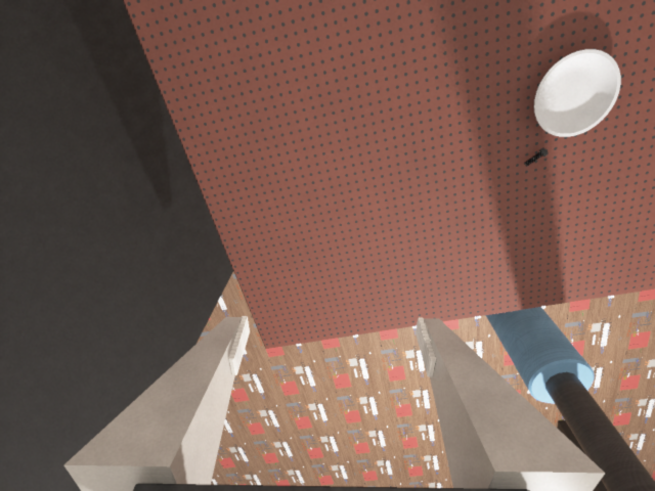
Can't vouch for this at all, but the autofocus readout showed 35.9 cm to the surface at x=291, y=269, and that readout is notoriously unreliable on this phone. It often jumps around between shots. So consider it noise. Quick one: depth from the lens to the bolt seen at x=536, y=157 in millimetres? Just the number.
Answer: 377
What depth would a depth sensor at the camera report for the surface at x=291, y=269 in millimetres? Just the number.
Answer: 460
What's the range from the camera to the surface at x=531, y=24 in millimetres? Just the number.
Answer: 328
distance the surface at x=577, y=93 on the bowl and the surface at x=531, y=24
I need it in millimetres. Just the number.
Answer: 83
